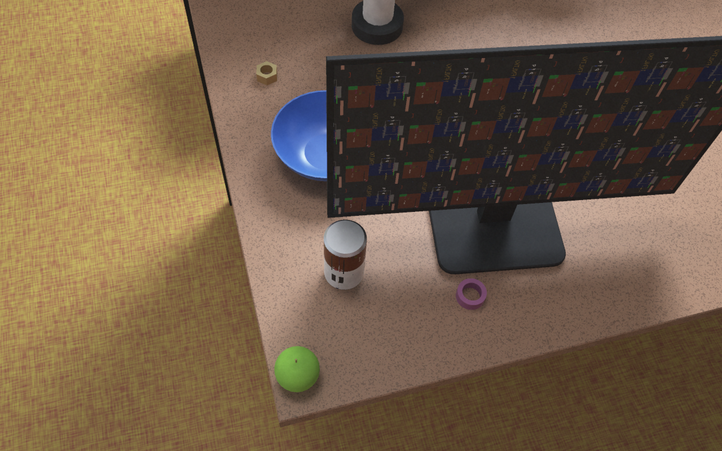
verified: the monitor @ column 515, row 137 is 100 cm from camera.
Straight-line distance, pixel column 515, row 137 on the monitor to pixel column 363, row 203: 25.4 cm.
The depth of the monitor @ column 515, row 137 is 100 cm.
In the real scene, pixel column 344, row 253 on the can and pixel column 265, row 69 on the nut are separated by 49.5 cm, point to point.
